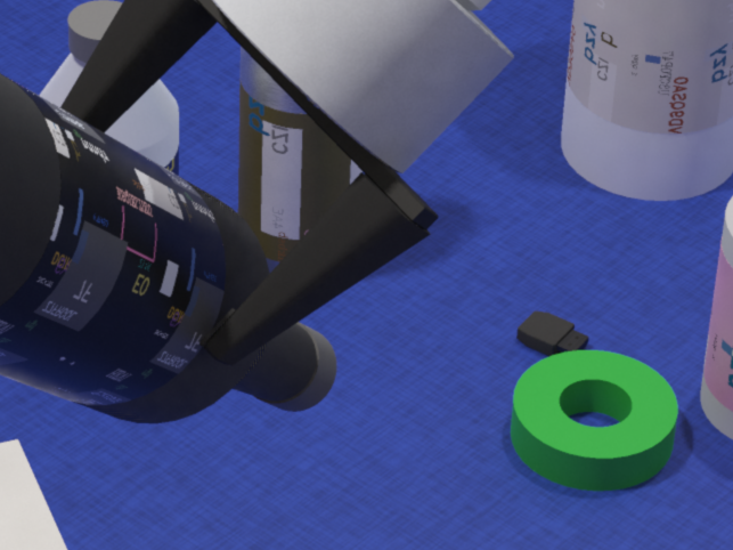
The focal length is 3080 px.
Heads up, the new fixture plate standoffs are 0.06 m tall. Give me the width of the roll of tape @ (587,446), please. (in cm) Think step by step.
Distance ≈ 133.0 cm
Opposite edges: (512, 413), (675, 428)
Size in the image = sqrt((675 - 512)^2 + (428 - 413)^2) = 164 px
True size = distance * size in the image / focal length = 133.0 * 164 / 3080 = 7.1 cm
